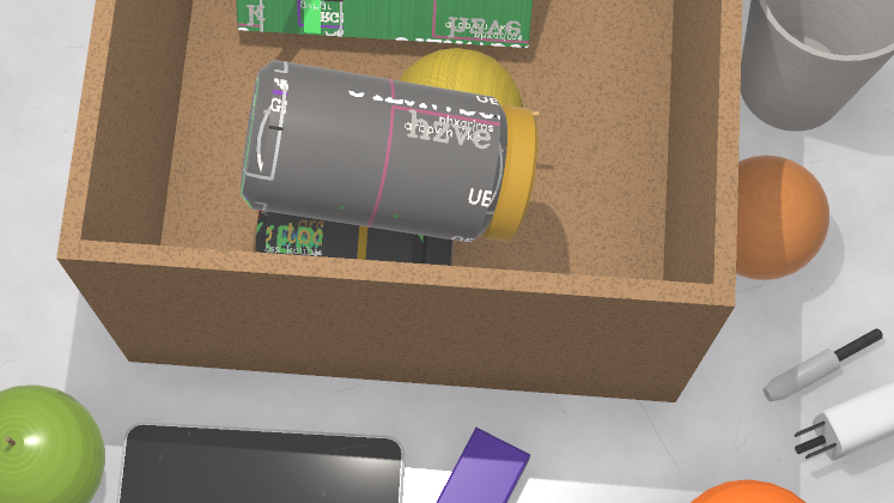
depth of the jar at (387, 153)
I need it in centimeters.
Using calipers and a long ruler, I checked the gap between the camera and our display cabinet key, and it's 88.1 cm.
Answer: about 70.8 cm
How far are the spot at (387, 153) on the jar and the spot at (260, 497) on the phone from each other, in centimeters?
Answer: about 21 cm
